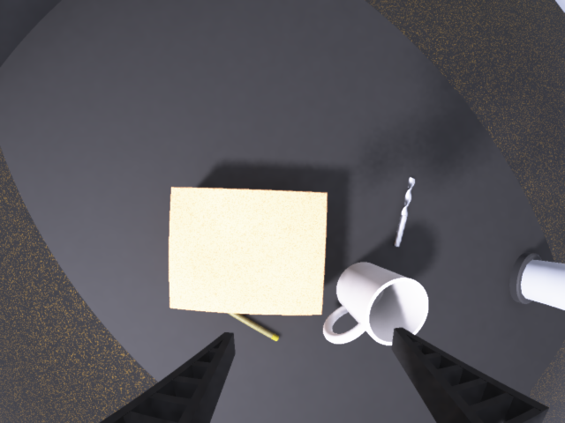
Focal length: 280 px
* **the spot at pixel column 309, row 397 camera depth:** 32 cm.
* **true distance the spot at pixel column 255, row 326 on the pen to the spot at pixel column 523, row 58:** 253 cm.
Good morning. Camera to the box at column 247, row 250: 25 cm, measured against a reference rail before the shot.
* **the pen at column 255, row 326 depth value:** 31 cm.
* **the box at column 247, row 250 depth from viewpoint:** 25 cm.
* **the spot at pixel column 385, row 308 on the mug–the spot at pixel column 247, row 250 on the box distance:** 18 cm.
